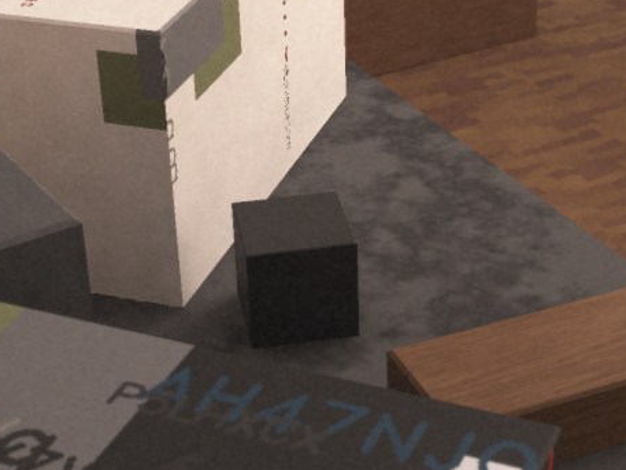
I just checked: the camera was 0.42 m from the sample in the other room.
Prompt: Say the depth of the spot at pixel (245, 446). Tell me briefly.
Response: 0.223 m, roughly.

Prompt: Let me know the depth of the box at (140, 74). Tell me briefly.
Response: Roughly 0.361 m from the viewpoint.

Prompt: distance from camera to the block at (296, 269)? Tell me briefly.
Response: That's 0.366 m.

